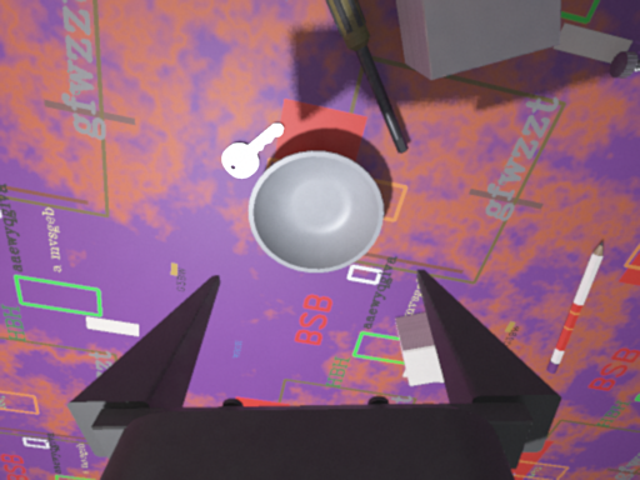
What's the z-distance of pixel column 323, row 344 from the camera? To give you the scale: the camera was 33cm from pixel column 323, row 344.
33cm
